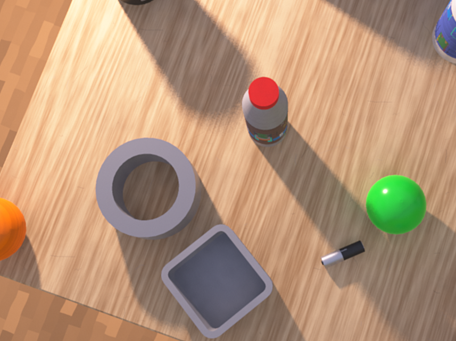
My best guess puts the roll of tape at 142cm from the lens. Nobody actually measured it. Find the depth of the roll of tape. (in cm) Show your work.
Physical size ≈ 11.9 cm
Edges: (111, 152), (184, 226)
Apparent size = sqrt((184 - 111)^2 + (226 - 152)^2) = 104 px
Focal length ≈ 620 px
Distance from the camera = focal length * physical size / apparent size = 620 * 11.9 / 104 = 70.9 cm
